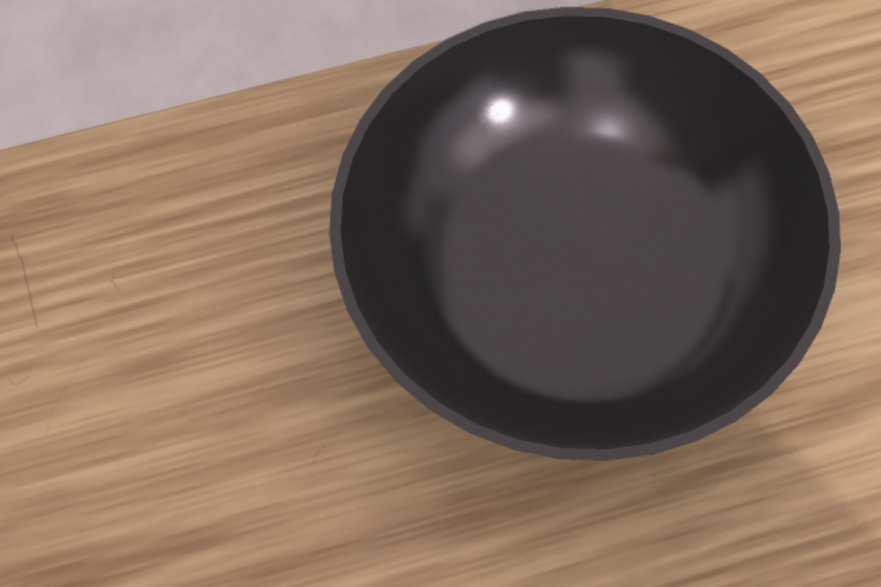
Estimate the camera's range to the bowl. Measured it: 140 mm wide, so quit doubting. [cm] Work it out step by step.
True size: about 14.0 cm (from the question)
Edges: (329, 233), (840, 233)
Size in pixels = 840 - 329 = 511 px
Focal length: about 2480 px
Depth = focal length * true size / size in pixels = 2480 * 14.0 / 511 = 67.9 cm
